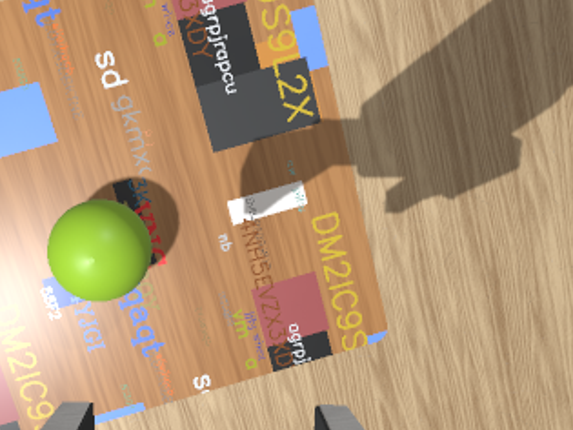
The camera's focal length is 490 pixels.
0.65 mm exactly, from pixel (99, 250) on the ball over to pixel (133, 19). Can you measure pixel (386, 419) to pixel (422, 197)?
154 mm
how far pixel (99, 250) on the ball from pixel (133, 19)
Roughly 141 mm. The 0.65 mm figure must have the wrong number or unit.
